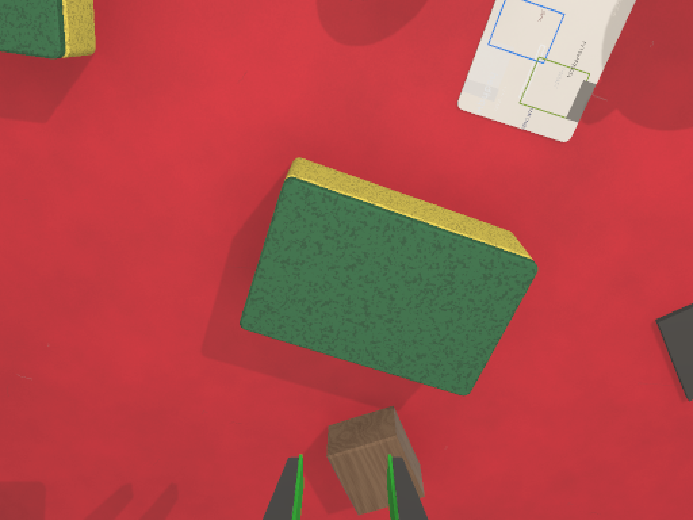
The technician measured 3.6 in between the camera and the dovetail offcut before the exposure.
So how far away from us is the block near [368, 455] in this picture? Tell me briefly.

11 in or so.

